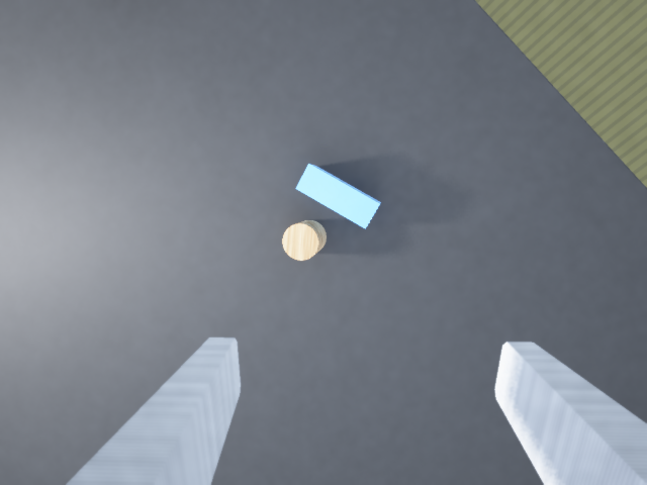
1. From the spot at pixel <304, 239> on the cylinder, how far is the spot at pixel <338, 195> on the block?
5.2 cm
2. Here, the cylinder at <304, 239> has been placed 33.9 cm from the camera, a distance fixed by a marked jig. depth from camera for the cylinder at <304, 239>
33.9 cm
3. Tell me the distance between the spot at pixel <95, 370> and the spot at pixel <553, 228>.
58 cm
